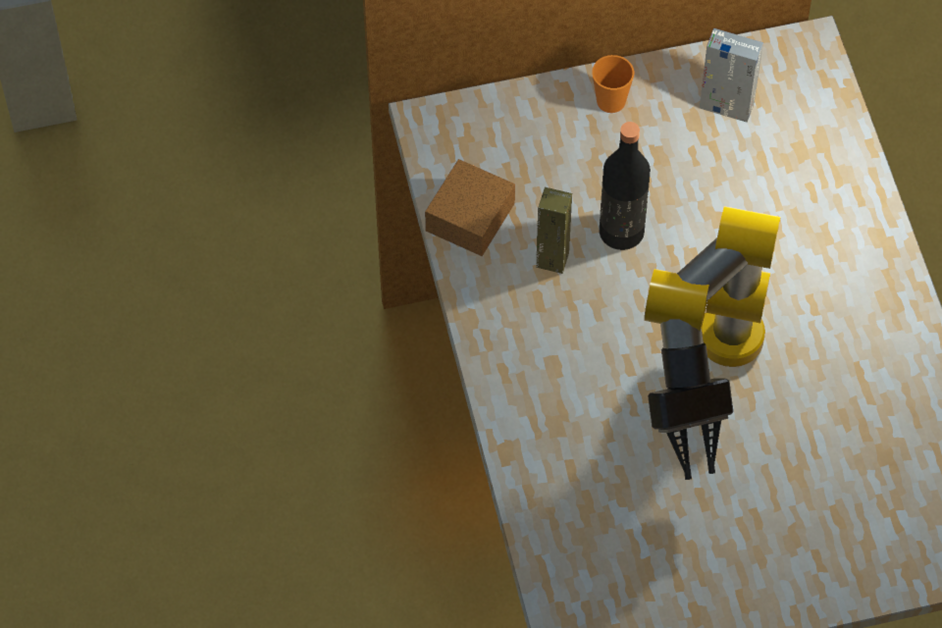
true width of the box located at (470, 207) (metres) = 0.12
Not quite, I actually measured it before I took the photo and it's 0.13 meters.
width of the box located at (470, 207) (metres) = 0.13
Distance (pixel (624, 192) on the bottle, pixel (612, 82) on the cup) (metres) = 0.4
